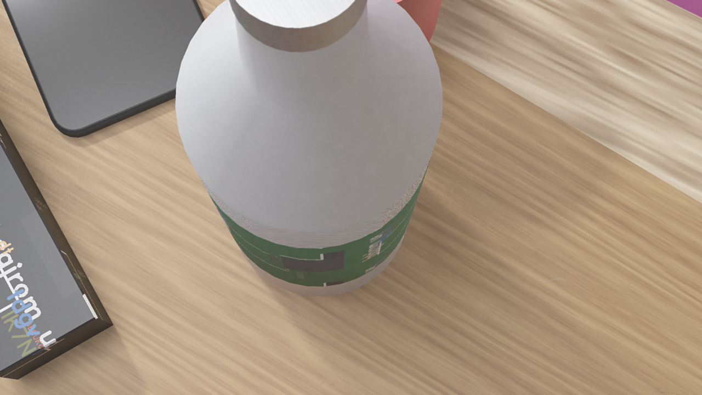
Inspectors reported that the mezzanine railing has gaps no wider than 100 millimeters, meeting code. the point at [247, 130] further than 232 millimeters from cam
yes
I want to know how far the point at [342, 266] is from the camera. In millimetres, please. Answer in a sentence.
The depth at the point at [342, 266] is 455 millimeters.
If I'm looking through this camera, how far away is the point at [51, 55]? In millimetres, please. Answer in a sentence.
The range from the camera to the point at [51, 55] is 555 millimeters.
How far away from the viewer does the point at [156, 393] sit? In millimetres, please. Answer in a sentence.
The range from the camera to the point at [156, 393] is 539 millimeters.
